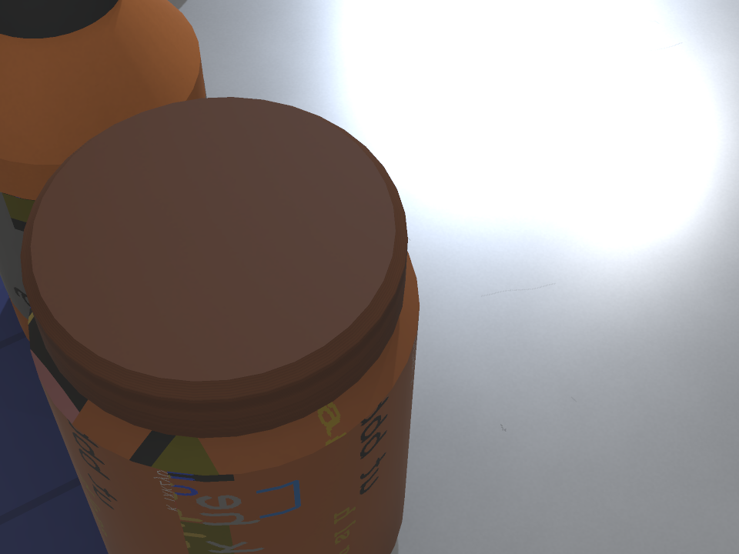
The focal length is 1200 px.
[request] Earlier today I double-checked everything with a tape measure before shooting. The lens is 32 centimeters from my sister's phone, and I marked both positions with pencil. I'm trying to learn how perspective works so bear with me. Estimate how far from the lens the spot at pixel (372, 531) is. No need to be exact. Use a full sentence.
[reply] The camera depth at the spot at pixel (372, 531) is 23 centimeters.
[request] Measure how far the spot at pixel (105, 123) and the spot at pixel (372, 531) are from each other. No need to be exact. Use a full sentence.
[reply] The direct distance between the spot at pixel (105, 123) and the spot at pixel (372, 531) works out to 9 centimeters.
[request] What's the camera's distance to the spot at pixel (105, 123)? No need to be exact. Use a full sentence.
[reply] The camera depth at the spot at pixel (105, 123) is 23 centimeters.
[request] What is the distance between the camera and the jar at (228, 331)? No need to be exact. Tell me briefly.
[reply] The jar at (228, 331) sits 18 centimeters from the camera.
